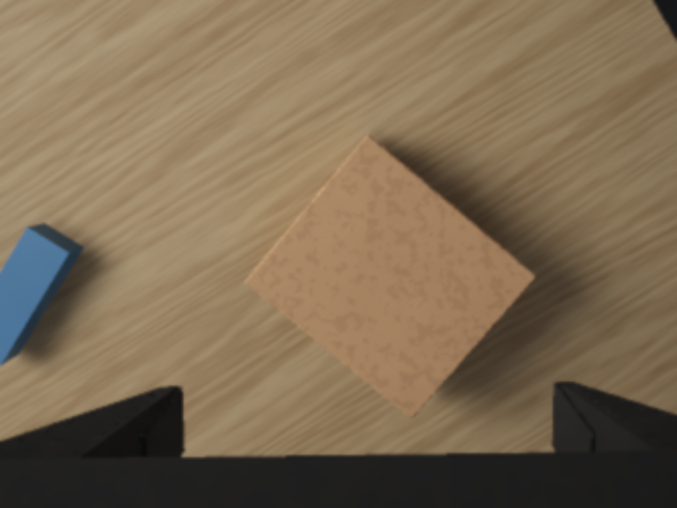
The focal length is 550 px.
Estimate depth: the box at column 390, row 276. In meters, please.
About 0.244 m

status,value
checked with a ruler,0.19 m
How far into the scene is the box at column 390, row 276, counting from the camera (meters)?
0.19 m

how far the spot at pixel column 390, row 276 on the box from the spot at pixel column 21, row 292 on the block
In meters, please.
About 0.139 m

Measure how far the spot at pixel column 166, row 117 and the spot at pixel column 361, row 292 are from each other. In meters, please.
About 0.101 m

